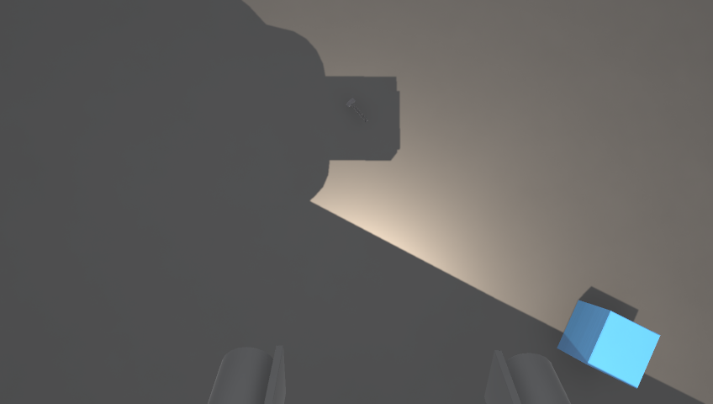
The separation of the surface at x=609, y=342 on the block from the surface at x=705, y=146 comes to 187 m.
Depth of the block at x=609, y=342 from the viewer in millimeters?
327 millimeters
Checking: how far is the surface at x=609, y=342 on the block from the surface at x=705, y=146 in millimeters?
That 187 m doesn't fit this picture. I'd estimate 187 millimeters.
